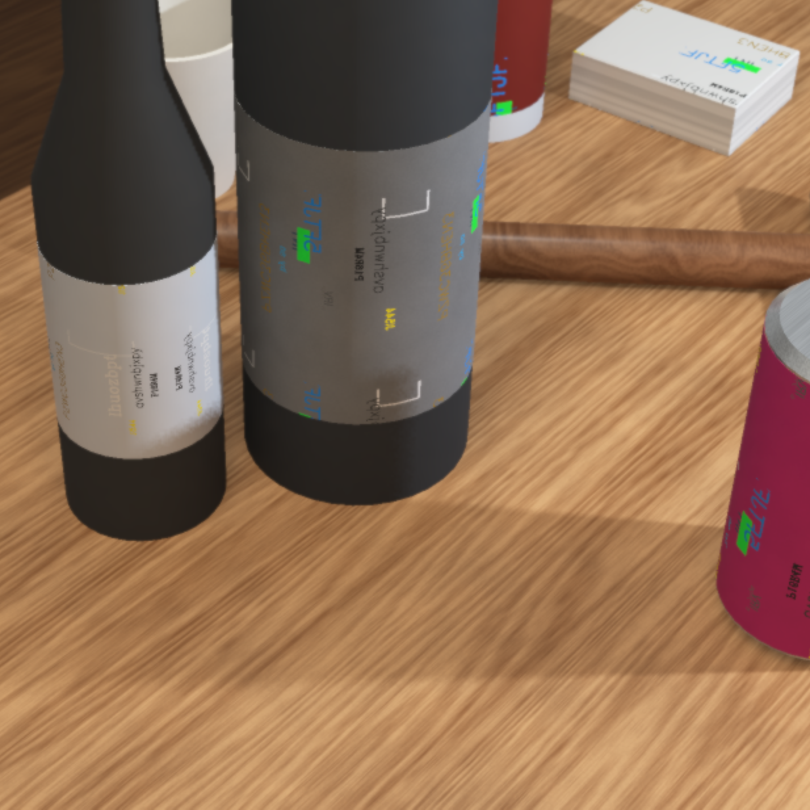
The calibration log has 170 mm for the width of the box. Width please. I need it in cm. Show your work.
Real size ≈ 17.0 cm, as given
There's nothing to calculate: the width is 17.0 cm.
